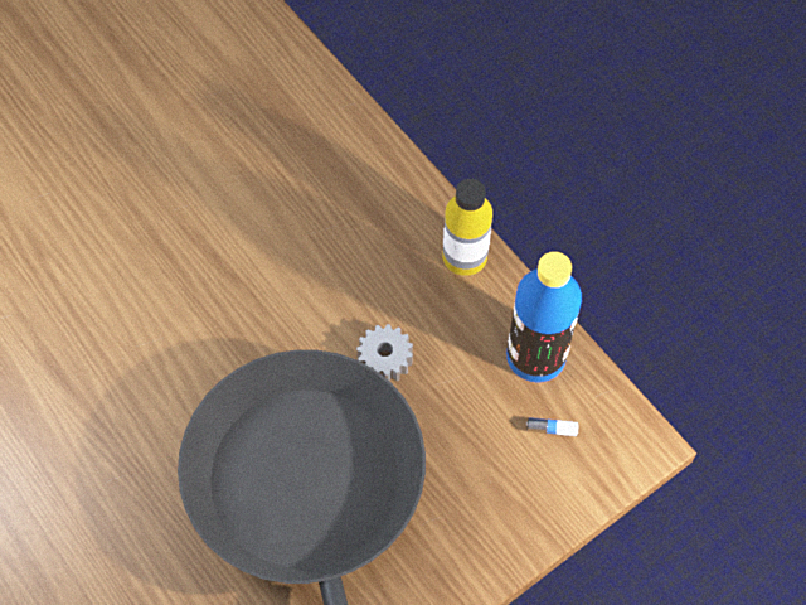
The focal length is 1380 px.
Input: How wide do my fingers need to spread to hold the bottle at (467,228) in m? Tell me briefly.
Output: Edge to edge, the bottle at (467,228) spans 0.05 meters.
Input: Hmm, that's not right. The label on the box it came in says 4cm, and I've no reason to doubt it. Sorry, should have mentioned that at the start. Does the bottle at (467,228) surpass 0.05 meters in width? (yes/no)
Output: No
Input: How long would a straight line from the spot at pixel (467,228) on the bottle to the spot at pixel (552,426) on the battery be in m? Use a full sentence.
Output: Measured in 3D, the distance from the spot at pixel (467,228) on the bottle to the spot at pixel (552,426) on the battery is 0.19 meters.
